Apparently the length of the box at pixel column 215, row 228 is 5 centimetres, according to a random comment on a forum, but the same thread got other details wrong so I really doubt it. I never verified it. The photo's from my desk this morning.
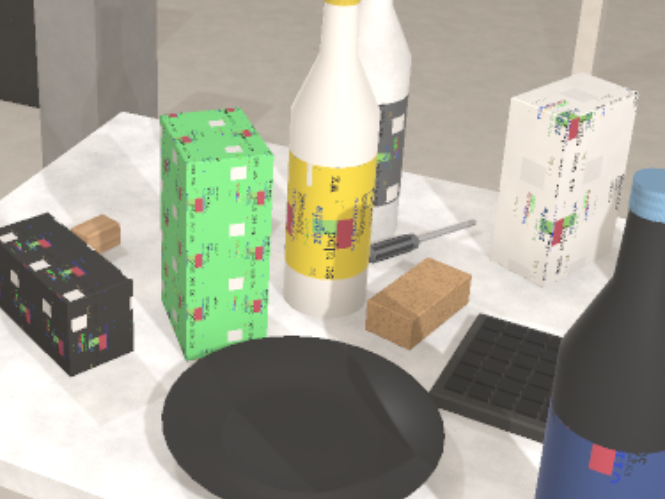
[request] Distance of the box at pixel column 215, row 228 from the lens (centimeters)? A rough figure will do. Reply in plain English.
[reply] 91 centimetres, roughly.
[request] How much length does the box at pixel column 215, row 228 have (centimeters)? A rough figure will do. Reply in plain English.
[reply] About 20 centimetres.
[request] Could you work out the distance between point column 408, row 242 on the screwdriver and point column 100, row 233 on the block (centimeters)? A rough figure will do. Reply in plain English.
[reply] My estimate is 30 centimetres.
